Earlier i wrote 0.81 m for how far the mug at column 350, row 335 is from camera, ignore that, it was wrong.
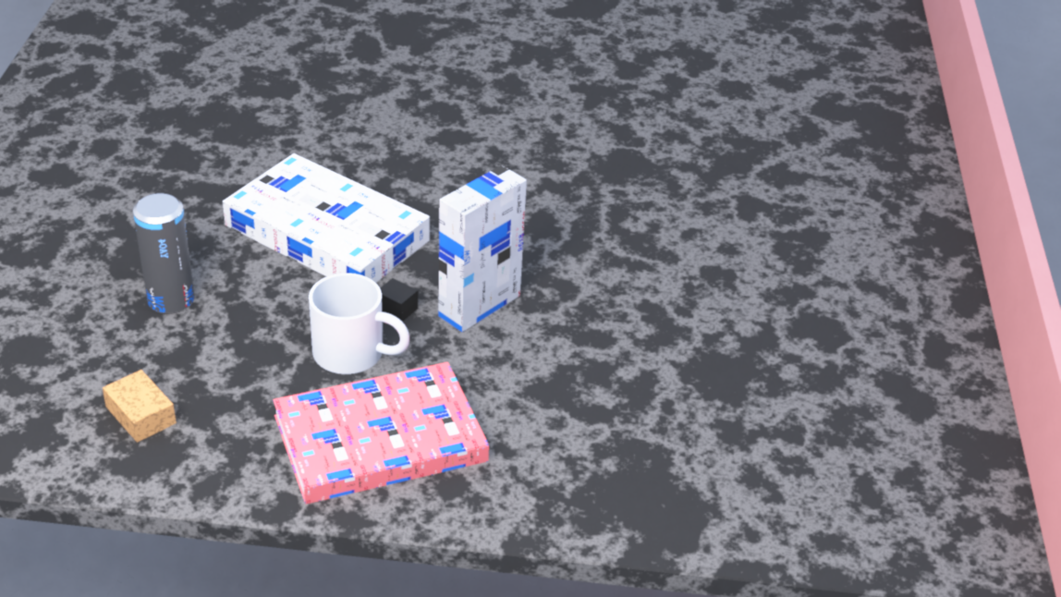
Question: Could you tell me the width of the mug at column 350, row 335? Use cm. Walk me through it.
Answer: Depth ≈ 157.1 cm
Endpoints: (311, 340), (381, 306)
Span in the image = √((381 − 311)² + (340 − 306)²) = 78 px
Focal length ≈ 1480 px
Physical span = depth × span in the image / focal length = 157.1 × 78 / 1480 = 8.3 cm
